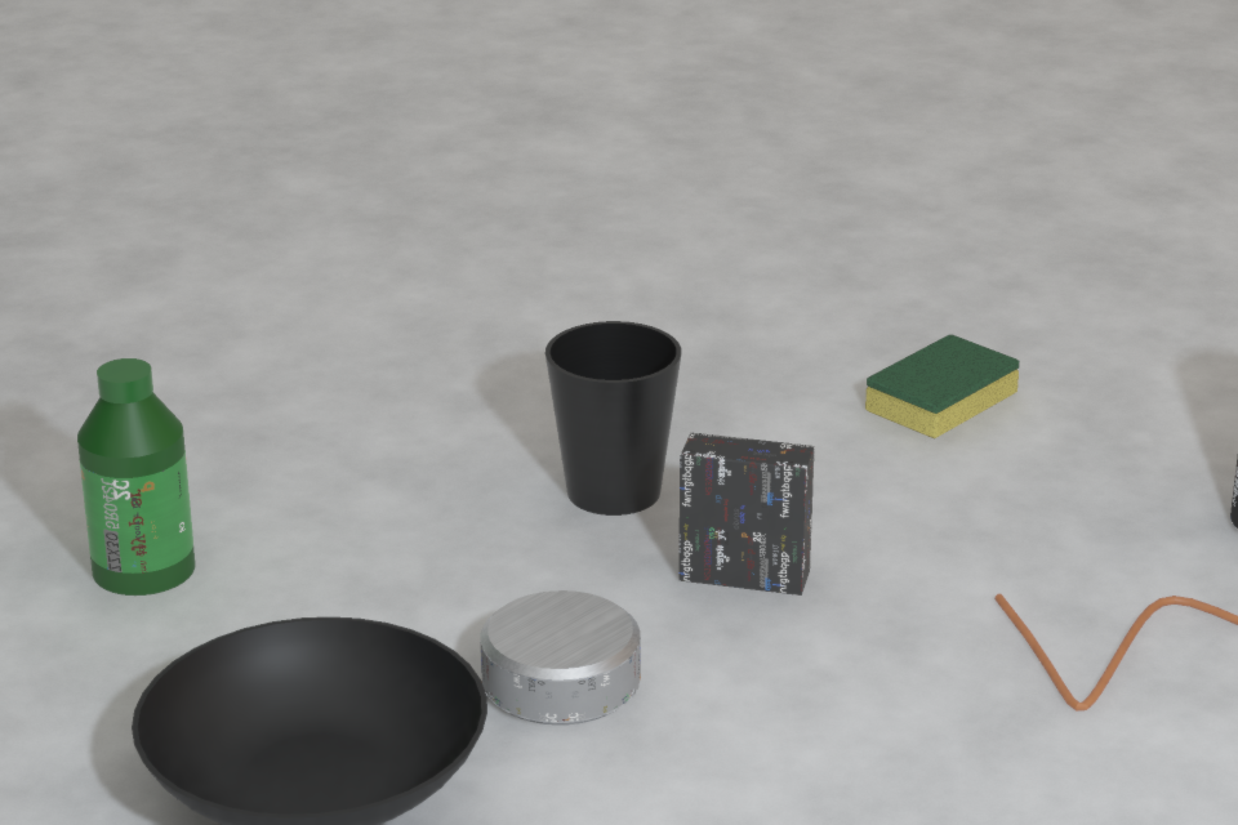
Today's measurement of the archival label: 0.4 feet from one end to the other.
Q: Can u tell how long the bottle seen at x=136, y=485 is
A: 0.4 feet
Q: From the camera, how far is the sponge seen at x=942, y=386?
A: 5.6 feet
